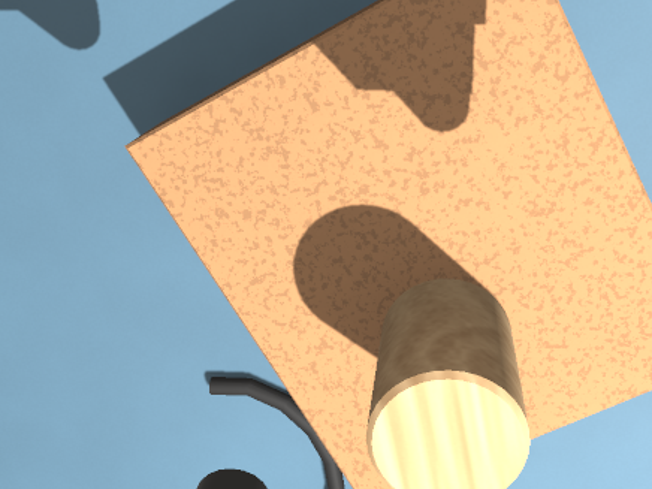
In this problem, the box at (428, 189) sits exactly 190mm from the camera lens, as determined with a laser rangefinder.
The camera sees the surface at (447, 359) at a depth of 159mm.
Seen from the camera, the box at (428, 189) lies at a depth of 190mm.
